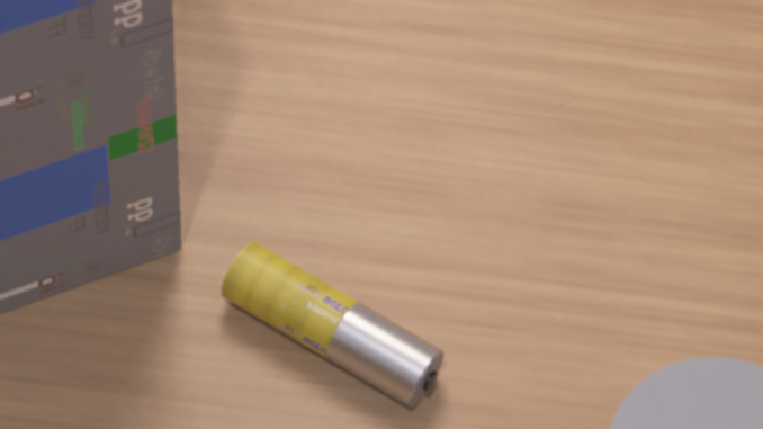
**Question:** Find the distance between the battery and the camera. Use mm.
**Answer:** approx. 633 mm

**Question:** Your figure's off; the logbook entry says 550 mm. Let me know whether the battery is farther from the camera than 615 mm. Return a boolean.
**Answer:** false

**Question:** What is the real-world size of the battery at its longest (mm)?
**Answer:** approx. 45 mm

